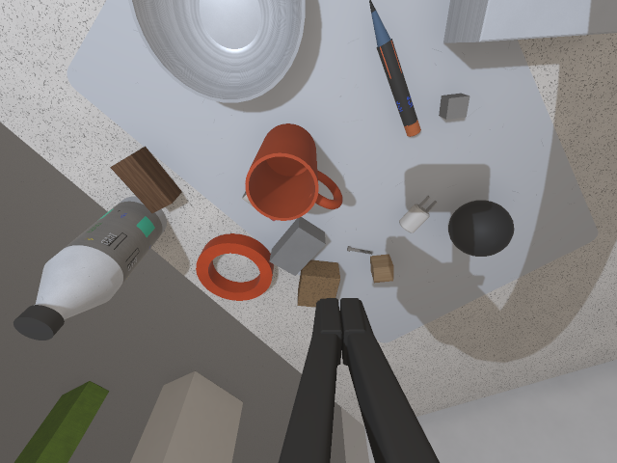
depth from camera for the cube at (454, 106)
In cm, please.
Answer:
29.9 centimetres
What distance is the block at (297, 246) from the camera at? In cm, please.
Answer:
38.5 centimetres
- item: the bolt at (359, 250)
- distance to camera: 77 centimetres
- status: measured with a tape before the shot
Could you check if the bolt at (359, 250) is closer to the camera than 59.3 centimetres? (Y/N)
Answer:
N
